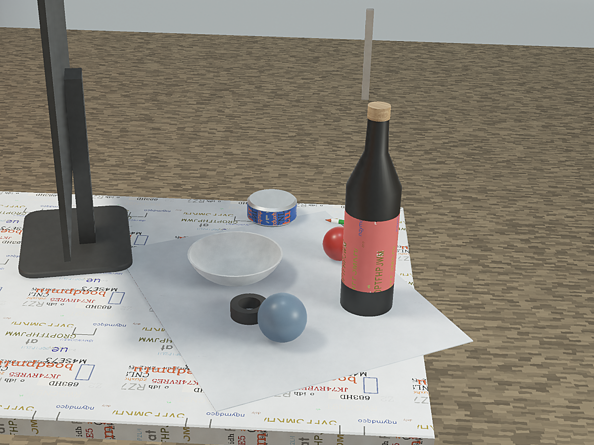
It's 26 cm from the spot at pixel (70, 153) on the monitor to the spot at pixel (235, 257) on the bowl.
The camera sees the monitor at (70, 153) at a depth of 121.5 cm.
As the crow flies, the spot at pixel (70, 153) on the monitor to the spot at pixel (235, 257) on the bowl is 26 cm.
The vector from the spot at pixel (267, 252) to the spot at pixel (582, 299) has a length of 164.1 cm.
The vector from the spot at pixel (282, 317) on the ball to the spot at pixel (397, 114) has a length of 303.1 cm.
